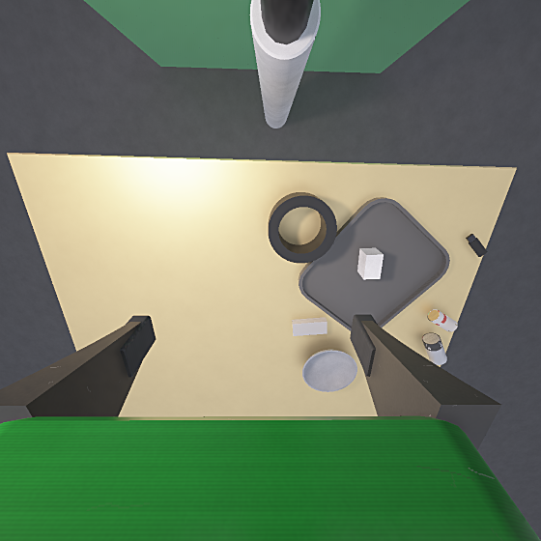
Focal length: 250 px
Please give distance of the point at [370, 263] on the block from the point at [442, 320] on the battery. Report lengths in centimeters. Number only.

20.8

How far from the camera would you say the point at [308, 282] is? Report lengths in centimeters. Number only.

48.6

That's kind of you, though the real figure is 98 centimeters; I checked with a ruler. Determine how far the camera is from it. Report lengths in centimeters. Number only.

98

